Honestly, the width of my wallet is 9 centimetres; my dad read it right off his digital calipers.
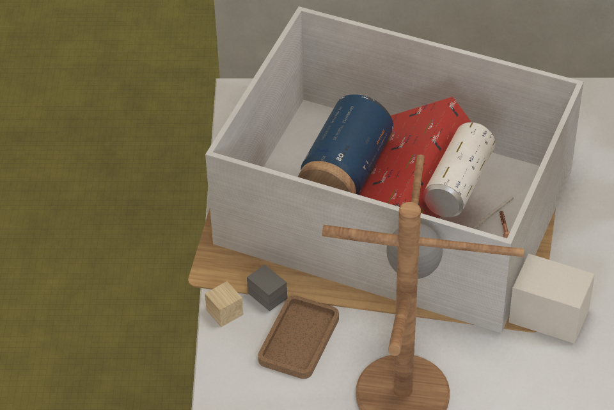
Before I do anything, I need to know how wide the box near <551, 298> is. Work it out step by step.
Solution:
Depth ≈ 216.0 cm
Endpoints: (513, 286), (588, 309)
Size in the image = √((588 − 513)² + (309 − 286)²) = 78 px
Focal length ≈ 1740 px
Actual size = depth × size in the image ÷ focal length = 216.0 × 78 ÷ 1740 = 9.7 cm
